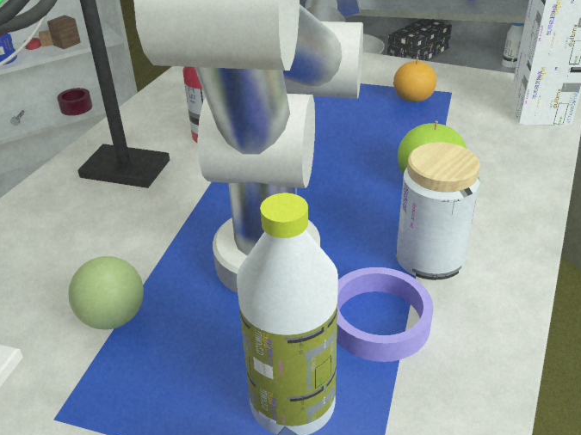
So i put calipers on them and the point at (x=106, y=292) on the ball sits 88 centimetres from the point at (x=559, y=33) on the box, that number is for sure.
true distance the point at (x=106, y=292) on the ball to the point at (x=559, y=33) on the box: 88 centimetres.
